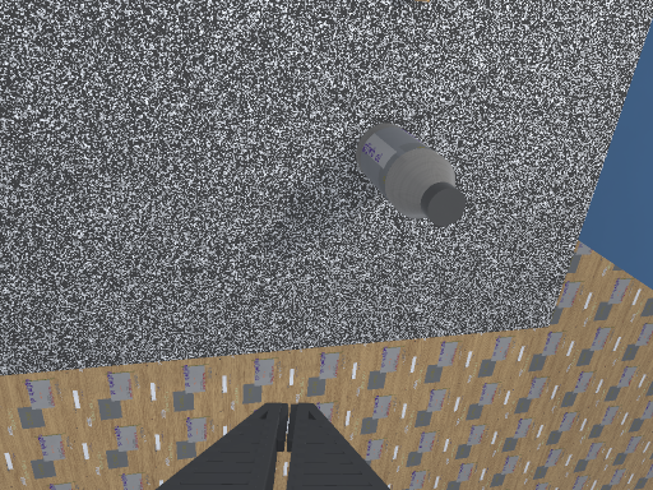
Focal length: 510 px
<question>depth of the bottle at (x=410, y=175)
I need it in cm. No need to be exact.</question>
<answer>About 39 centimetres</answer>
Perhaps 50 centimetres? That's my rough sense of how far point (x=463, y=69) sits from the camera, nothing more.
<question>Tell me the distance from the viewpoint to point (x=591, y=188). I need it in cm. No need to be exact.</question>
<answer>About 57 centimetres</answer>
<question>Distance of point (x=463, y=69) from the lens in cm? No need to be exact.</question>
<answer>About 47 centimetres</answer>
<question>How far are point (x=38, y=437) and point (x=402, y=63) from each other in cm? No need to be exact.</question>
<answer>About 138 centimetres</answer>
